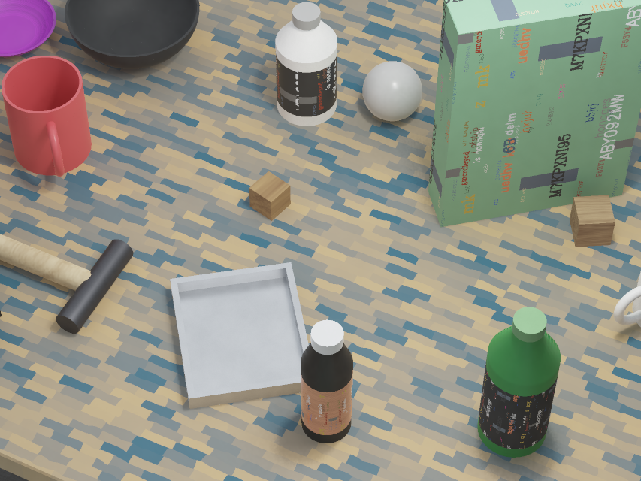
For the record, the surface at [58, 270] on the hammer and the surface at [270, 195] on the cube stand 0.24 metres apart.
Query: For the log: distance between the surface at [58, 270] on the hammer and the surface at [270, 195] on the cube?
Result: Straight line: 0.24 metres.
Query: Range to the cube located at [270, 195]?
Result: The camera is 1.84 metres from the cube located at [270, 195].
